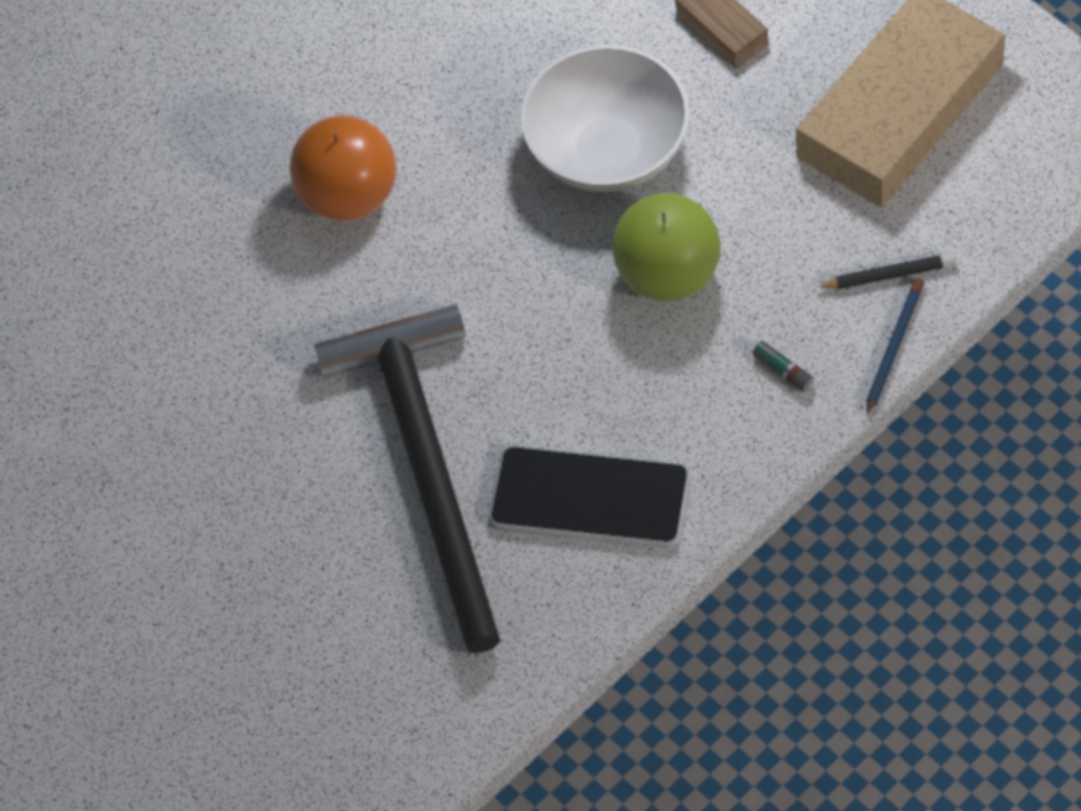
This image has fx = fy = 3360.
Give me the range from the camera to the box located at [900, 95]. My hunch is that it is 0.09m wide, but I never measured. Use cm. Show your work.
True span ~ 9.0 cm
Edges: (857, 59), (944, 132)
Apparent span = sqrt((944 - 857)**2 + (132 - 59)**2) = 114 px
Distance from the camera = focal length * true span / apparent span = 3360 * 9.0 / 114 = 265.3 cm
